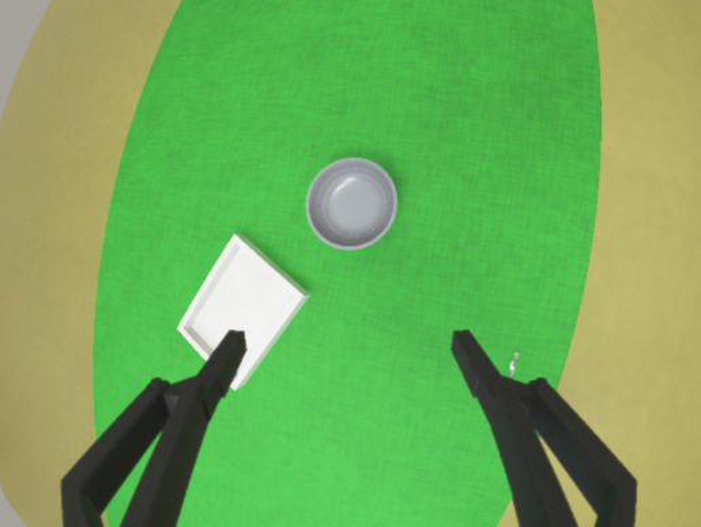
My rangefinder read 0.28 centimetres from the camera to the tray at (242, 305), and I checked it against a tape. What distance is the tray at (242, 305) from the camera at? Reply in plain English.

Roughly 37.4 centimetres. The 0.28 centimetres figure must have the wrong number or unit.

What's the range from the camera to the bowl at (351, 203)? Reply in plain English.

About 34.4 centimetres from the camera.

